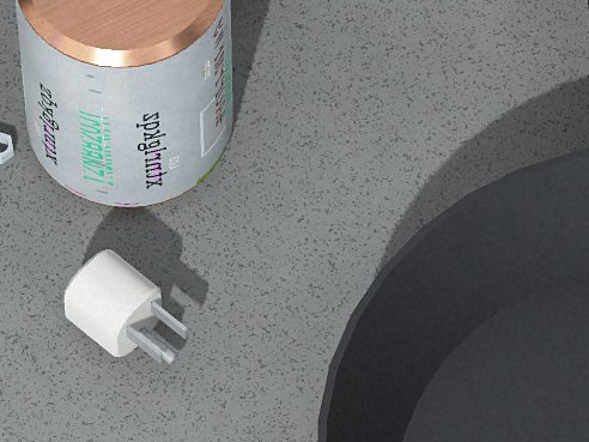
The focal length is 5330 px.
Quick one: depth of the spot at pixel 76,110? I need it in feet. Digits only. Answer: 6
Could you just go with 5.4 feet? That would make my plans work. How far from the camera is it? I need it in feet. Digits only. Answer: 6
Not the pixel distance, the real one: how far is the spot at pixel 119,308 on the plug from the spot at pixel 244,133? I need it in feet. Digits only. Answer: 0.3
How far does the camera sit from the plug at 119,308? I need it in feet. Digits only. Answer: 6.1
